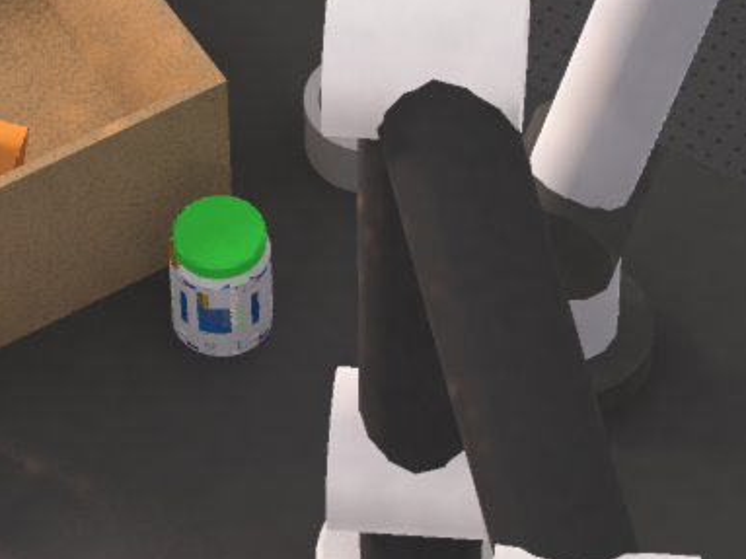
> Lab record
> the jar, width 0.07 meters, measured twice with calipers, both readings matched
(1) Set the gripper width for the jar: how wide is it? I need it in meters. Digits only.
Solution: 0.07
